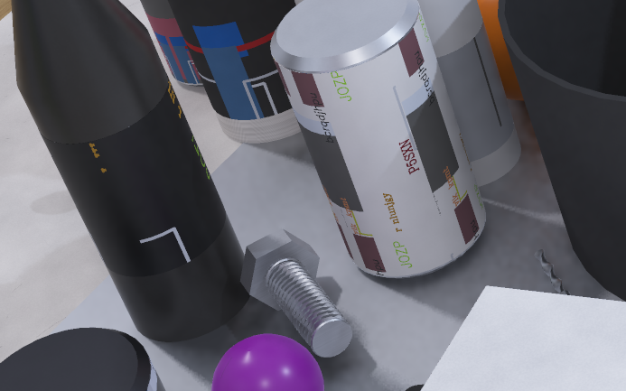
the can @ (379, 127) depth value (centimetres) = 78
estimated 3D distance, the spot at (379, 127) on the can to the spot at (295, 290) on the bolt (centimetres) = 8.5
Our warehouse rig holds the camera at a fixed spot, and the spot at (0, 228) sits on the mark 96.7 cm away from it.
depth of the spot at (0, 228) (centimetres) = 96.7
